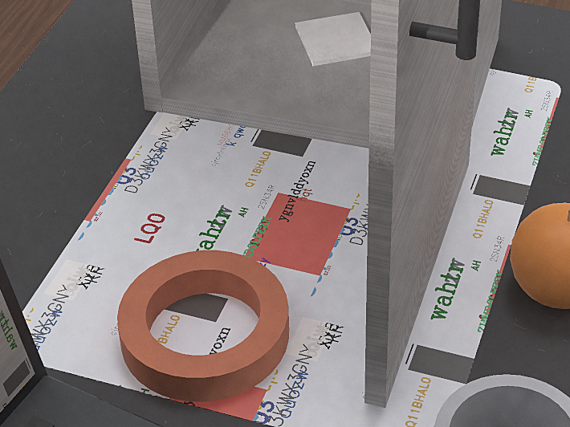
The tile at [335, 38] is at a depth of 45.6 in.
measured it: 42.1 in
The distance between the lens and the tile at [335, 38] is 42.1 in.
